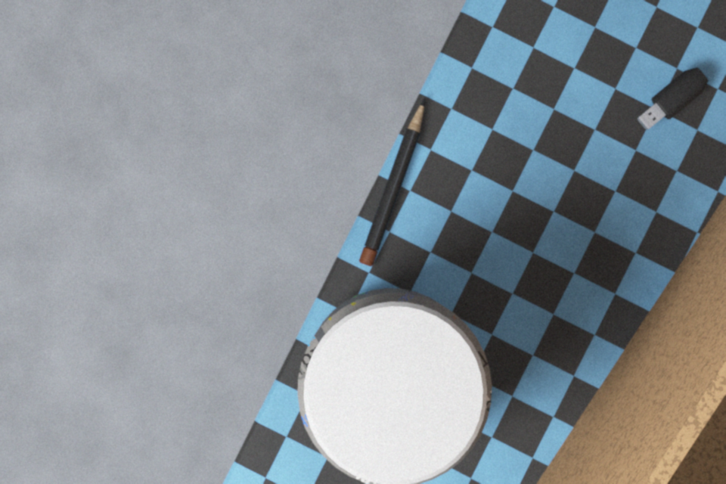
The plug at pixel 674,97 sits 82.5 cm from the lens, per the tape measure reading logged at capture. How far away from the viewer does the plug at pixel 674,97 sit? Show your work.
Depth = 82.5 cm (from the question)
No estimate is needed, so the answer is 82.5 cm.
